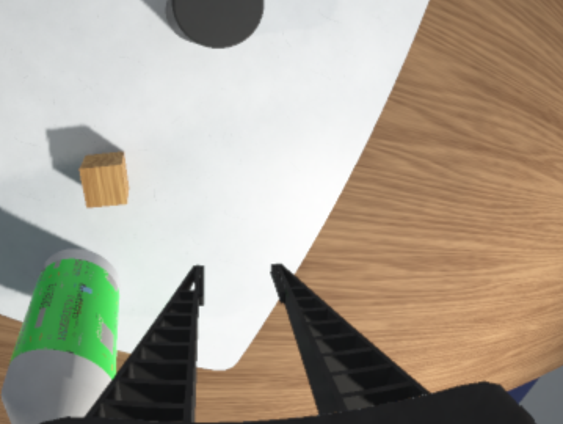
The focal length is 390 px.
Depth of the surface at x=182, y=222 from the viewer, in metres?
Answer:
0.297 m
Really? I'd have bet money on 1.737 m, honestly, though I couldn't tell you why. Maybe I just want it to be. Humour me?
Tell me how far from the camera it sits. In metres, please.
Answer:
0.297 m
